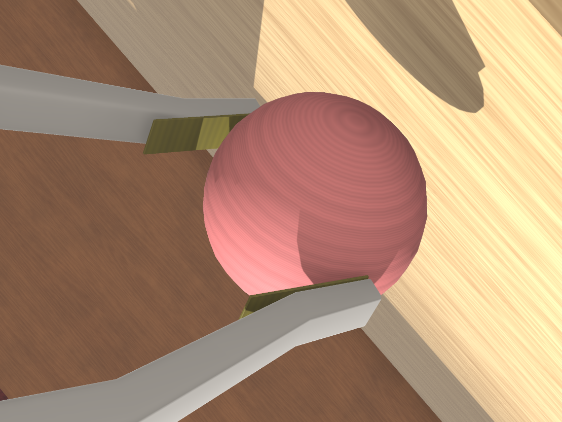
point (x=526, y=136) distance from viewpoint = 28.8 centimeters
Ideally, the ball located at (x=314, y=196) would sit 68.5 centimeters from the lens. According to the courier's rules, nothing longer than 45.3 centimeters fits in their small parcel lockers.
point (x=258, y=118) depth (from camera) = 28.9 centimeters
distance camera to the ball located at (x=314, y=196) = 27.1 centimeters
